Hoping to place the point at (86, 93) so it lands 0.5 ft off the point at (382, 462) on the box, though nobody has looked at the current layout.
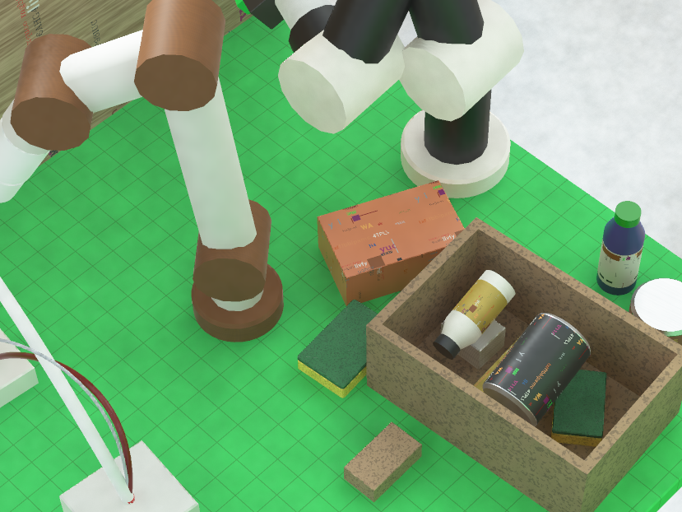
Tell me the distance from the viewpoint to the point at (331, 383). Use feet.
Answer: 6.8 ft.
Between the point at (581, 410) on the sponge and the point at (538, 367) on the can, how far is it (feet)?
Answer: 0.4 ft.
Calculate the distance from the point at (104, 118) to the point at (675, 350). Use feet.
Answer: 2.7 ft.
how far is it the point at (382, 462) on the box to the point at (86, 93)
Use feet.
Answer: 1.7 ft.
